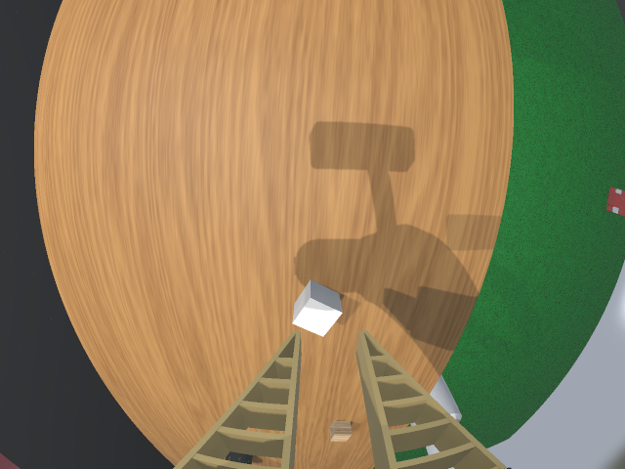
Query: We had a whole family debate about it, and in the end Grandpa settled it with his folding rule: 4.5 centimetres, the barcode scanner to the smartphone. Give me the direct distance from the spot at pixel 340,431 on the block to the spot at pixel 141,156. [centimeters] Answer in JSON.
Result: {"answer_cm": 41.3}
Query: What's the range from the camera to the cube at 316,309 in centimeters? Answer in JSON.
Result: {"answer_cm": 18.5}
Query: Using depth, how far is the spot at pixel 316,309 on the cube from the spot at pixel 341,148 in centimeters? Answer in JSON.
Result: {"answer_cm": 12.6}
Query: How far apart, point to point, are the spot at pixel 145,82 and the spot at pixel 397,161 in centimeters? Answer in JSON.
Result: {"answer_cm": 23.3}
